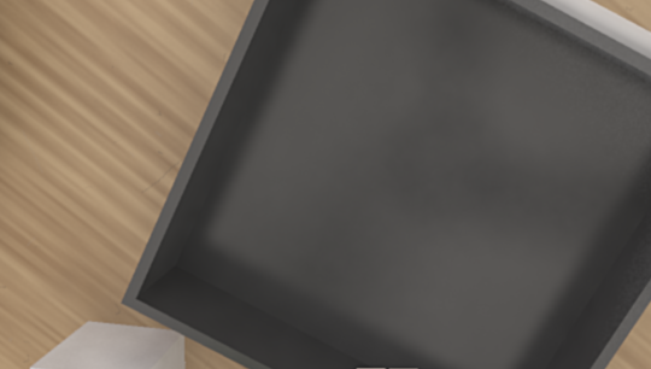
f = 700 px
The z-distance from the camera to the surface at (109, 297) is 304 mm.
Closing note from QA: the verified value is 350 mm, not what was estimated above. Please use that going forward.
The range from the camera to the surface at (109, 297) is 350 mm.
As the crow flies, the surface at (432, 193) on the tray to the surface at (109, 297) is 166 mm.
